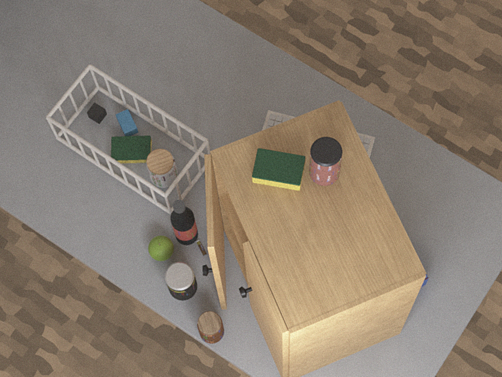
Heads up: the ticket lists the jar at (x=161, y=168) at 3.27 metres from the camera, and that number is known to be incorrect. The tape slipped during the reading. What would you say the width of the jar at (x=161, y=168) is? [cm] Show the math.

Depth ~ 281.5 cm
Edge pixels: (147, 171), (175, 164)
Size in pixels = sqrt((175 - 147)**2 + (171 - 164)**2) = 29 px
Focal length ~ 1090 px
True size = depth * size in pixels / focal length = 281.5 * 29 / 1090 = 7.5 cm
